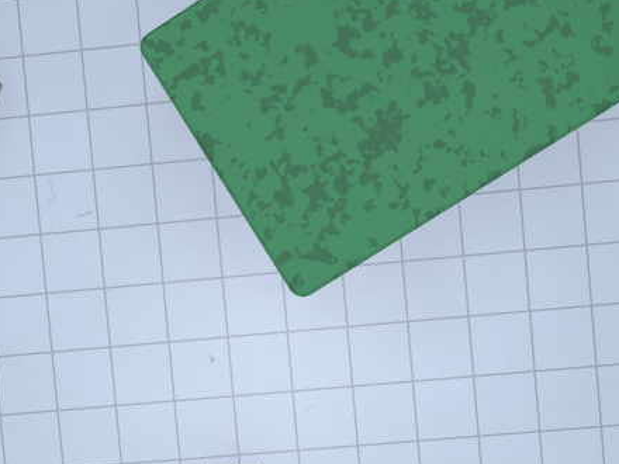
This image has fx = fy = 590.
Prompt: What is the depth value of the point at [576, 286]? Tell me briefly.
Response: Approximately 167 millimeters.

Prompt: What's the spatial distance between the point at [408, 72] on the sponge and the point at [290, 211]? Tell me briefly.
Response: Straight line: 42 millimeters.

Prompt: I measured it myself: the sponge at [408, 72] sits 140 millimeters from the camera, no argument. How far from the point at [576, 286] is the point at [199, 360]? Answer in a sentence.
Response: I get 107 millimeters.

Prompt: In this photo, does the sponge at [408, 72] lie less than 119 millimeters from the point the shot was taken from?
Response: no

